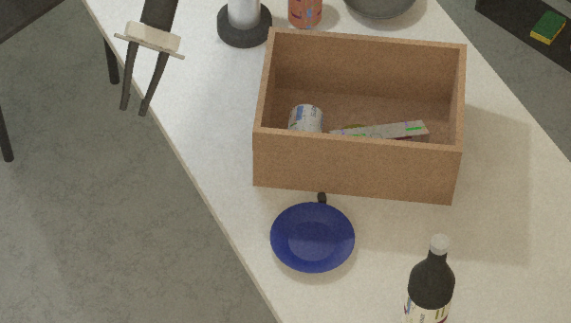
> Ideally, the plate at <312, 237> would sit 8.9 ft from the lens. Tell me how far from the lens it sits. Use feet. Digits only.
7.9
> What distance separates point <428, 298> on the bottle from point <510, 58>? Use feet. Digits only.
5.5
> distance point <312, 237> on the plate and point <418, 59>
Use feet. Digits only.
1.3
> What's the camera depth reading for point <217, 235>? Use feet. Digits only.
10.8
